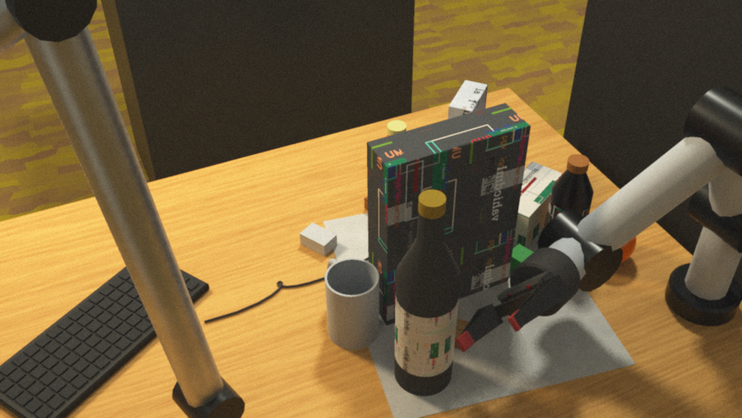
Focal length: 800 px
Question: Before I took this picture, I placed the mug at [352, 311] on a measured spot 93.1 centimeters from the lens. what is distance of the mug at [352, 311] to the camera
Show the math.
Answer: Depth ≈ 93.1 cm (your figure)
Answer: 93.1 cm
